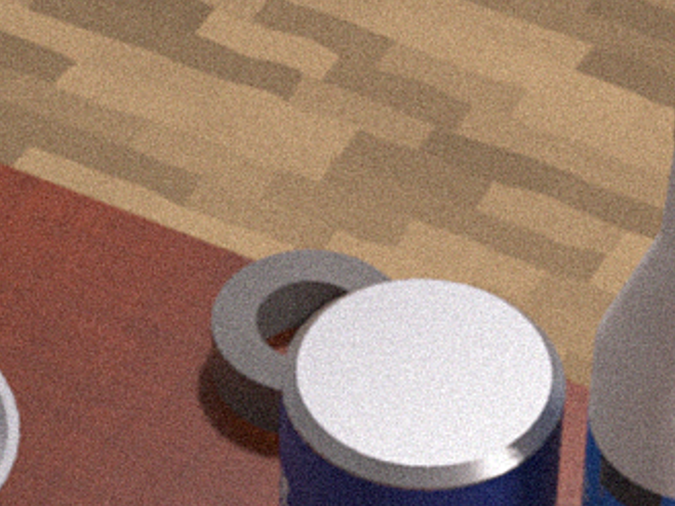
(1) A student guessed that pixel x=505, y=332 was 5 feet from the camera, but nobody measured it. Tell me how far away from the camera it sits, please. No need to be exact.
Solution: 4 feet
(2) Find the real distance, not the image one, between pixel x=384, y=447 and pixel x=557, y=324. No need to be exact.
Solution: 4 feet
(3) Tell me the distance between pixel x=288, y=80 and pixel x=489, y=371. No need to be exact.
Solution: 4 feet
